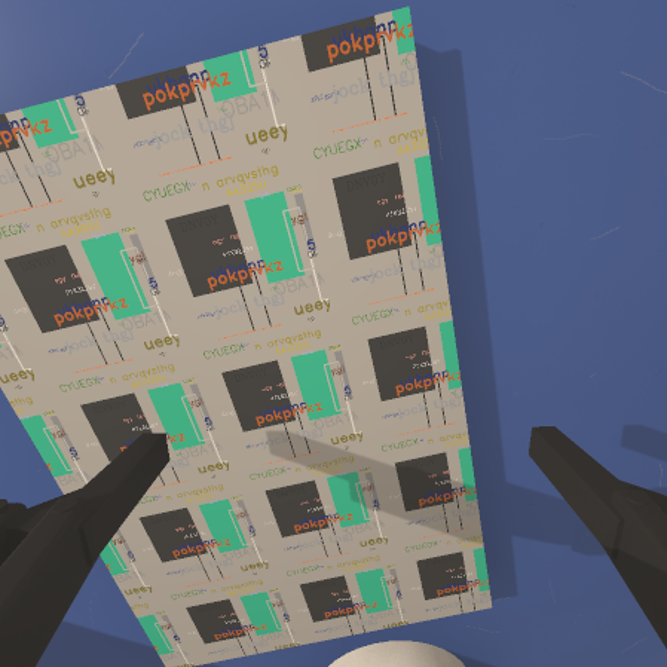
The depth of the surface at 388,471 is 0.159 metres.
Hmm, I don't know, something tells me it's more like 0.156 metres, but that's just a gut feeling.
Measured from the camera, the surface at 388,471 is 0.159 metres away.
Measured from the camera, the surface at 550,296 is 0.151 metres away.
